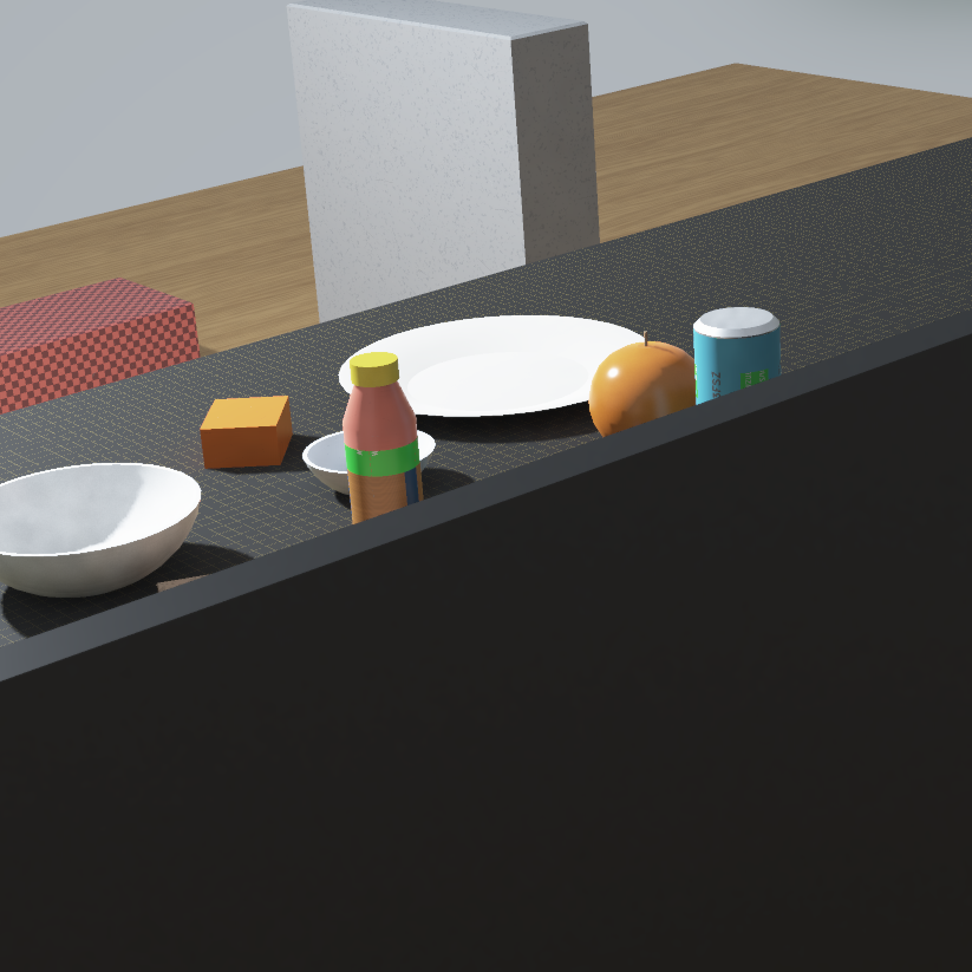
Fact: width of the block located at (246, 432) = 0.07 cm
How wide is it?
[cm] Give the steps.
0.07 cm can't be right, so I'll go by the picture.
Distance ≈ 158.8 cm
Edge pixels: (201, 434), (291, 429)
Size in the image = √((291 − 201)² + (434 − 429)²) = 90 px
Focal length ≈ 2240 px
Real size = distance × size in the image ÷ focal length = 158.8 × 90 ÷ 2240 = 6.4 cm
